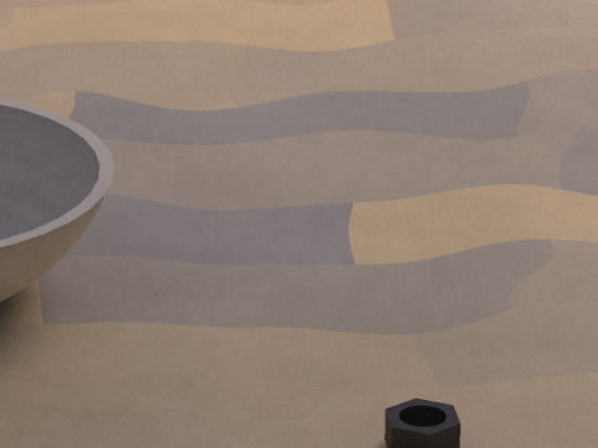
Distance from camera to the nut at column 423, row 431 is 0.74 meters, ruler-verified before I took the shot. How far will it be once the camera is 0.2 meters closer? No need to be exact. 0.54 meters
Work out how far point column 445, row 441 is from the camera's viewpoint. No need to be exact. 0.74 meters
